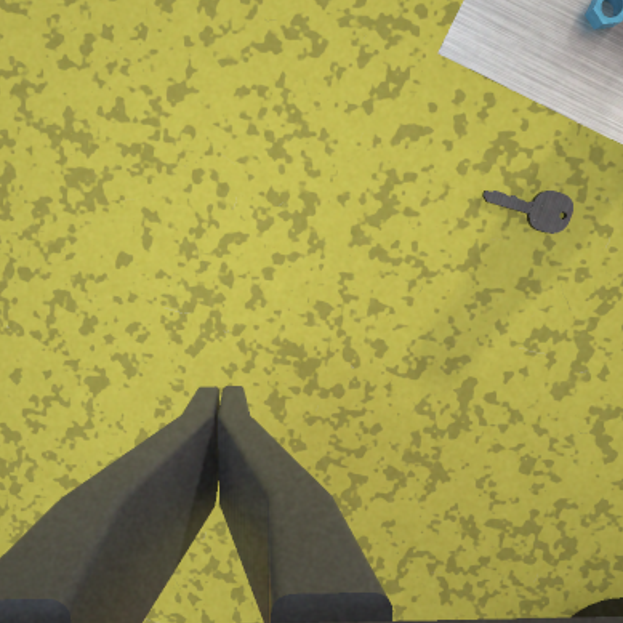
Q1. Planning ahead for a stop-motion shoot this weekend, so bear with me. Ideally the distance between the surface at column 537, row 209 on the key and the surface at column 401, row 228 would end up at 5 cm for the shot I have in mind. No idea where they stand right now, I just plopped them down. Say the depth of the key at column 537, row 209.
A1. 30 cm

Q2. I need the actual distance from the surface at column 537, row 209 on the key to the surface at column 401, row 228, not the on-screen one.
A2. 7 cm

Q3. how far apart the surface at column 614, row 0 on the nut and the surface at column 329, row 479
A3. 30 cm

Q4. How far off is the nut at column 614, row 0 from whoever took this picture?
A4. 29 cm

